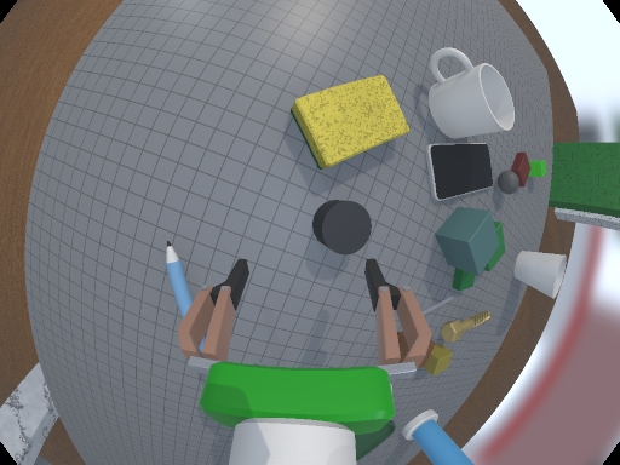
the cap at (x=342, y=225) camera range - 7.7 inches
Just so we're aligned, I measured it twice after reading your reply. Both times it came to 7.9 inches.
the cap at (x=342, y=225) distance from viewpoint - 7.9 inches
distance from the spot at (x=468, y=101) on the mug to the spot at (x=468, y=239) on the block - 6.1 inches
